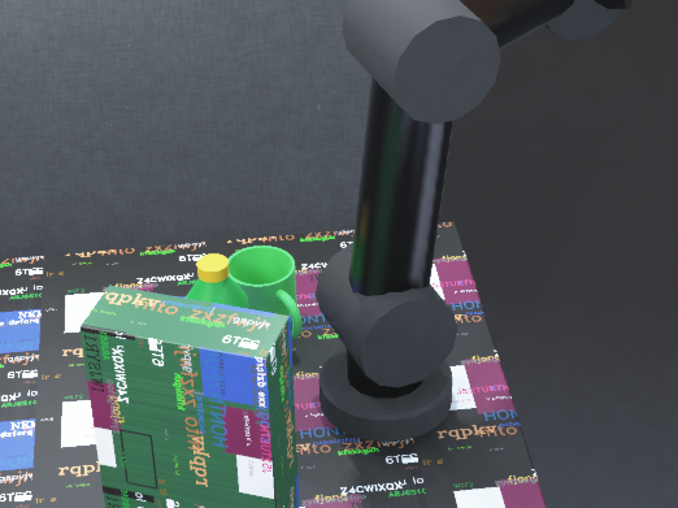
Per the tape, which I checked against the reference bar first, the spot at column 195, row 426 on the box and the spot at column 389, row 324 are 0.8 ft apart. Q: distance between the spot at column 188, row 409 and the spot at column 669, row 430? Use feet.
Straight line: 5.1 ft.
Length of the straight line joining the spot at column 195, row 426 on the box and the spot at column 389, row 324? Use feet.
From what you told me, 0.8 ft.
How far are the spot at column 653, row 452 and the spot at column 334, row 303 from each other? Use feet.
4.2 ft
